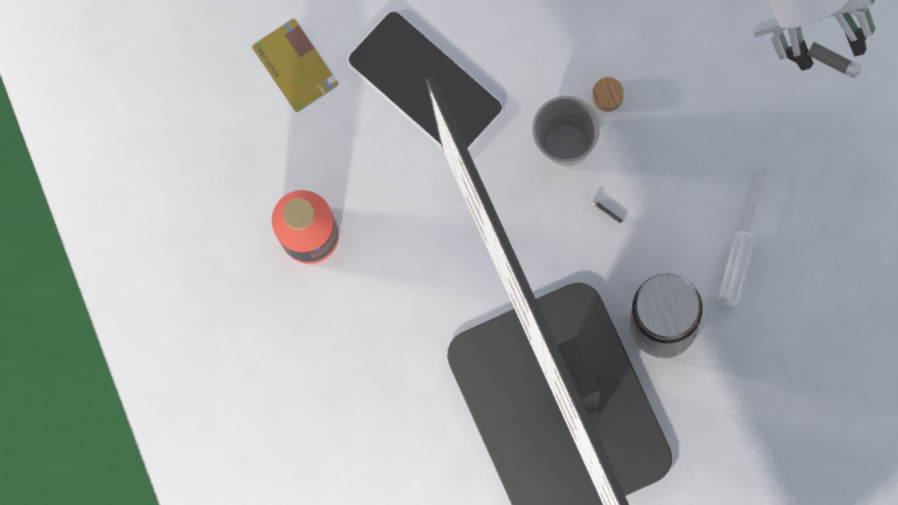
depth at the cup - 3.32 meters.
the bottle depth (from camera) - 3.17 meters.
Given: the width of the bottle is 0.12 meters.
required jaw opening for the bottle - 0.12 meters.
